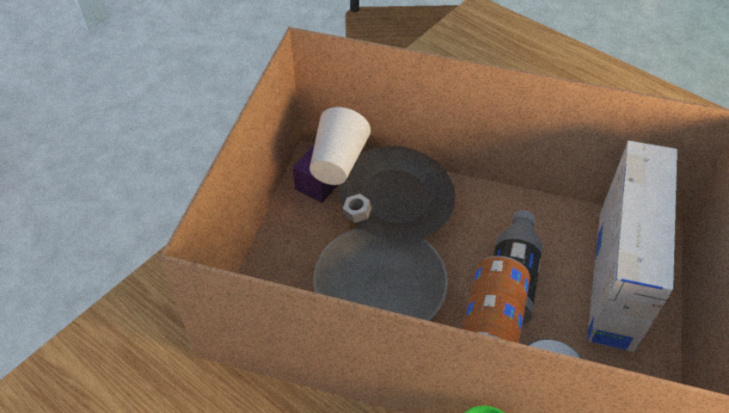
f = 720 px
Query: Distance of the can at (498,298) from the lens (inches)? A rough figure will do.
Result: 32 in.
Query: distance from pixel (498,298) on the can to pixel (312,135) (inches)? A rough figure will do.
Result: 18 in.
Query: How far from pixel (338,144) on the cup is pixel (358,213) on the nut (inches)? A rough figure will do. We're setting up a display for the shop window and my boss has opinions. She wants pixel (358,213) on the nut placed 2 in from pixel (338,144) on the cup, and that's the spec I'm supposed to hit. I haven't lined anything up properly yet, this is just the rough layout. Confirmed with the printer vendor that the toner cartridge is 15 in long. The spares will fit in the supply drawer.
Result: 4 in.
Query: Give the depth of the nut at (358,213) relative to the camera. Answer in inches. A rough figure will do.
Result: 37 in.
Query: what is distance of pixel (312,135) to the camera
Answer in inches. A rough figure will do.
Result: 45 in.
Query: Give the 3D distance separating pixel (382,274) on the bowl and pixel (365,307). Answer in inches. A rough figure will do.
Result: 11 in.
